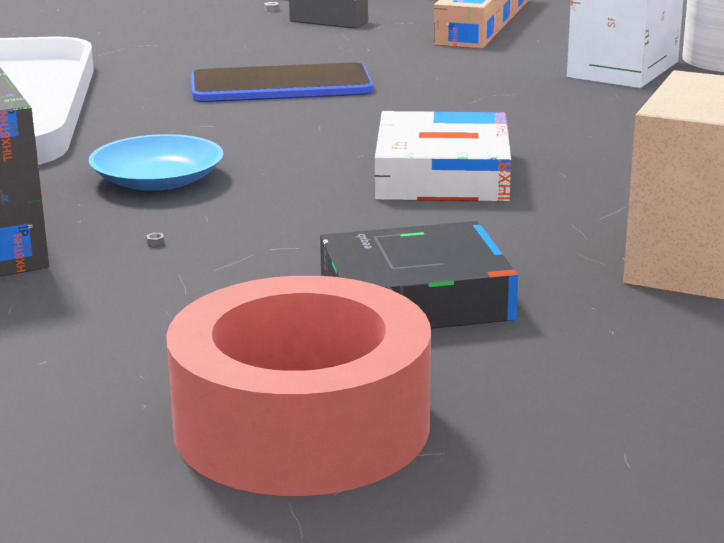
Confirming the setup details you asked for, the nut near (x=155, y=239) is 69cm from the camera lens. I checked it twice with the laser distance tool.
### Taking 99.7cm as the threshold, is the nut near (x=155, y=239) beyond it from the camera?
nope

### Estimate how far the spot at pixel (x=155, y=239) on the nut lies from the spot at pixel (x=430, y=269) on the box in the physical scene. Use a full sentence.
Going straight from the spot at pixel (x=430, y=269) on the box to the spot at pixel (x=155, y=239) on the nut covers 15.6cm.

